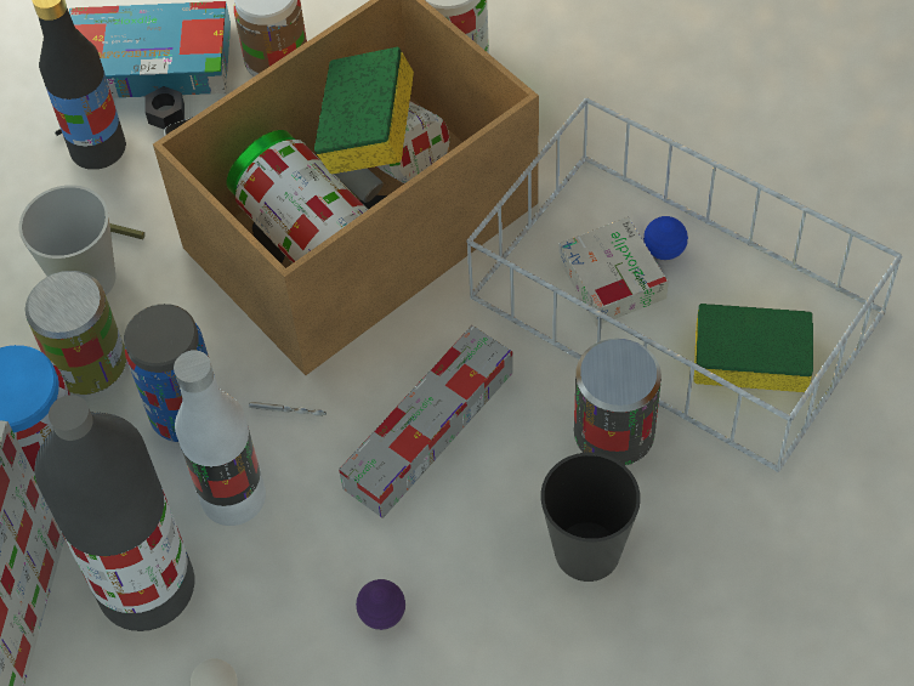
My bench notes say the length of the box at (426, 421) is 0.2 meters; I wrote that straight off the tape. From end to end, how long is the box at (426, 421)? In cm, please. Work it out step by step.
Physical size ~ 20.0 cm, as given
So the length is 20.0 cm.
